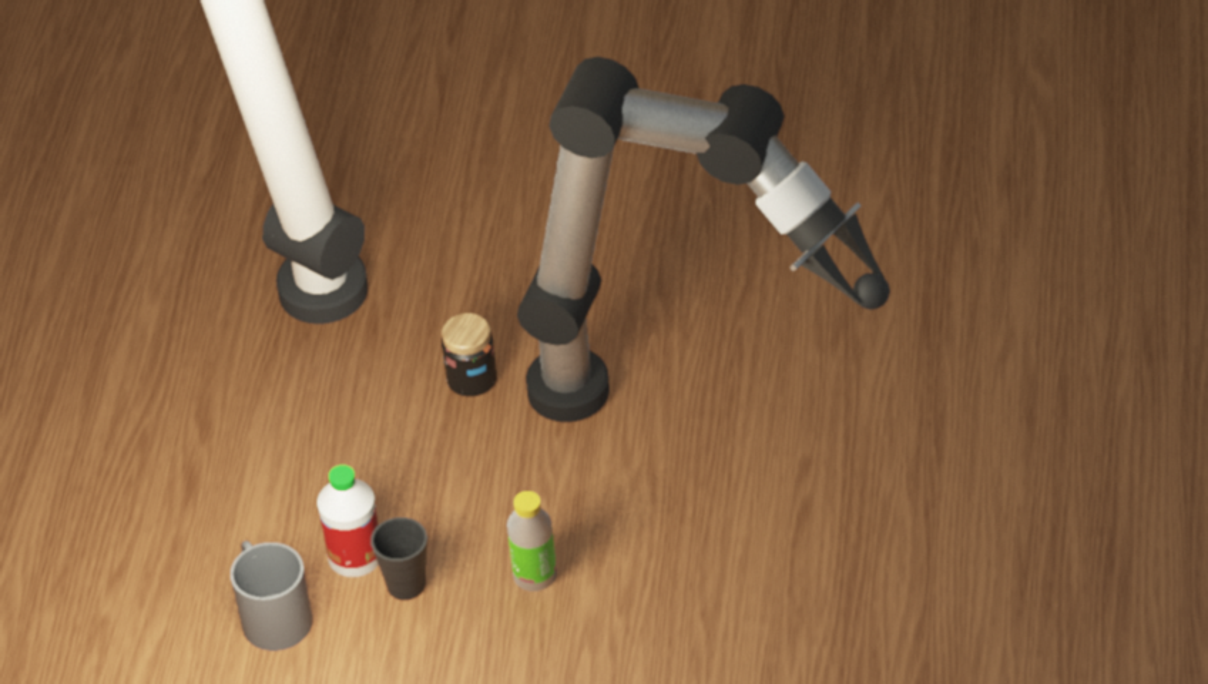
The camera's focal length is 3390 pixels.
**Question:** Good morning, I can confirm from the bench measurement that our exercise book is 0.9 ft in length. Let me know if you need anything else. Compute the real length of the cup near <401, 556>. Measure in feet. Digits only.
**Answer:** 0.3

